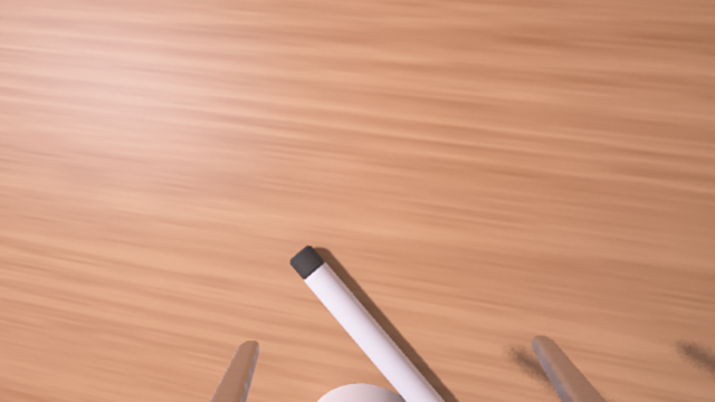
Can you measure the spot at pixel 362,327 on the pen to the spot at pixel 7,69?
0.189m

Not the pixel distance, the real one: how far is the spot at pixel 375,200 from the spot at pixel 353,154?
0.02m

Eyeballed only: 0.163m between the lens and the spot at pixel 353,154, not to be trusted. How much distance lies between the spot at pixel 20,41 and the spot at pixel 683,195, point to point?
0.27m

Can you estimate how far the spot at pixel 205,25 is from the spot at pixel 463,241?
0.133m

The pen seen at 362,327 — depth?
0.153m

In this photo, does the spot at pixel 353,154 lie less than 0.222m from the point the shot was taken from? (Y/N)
Y

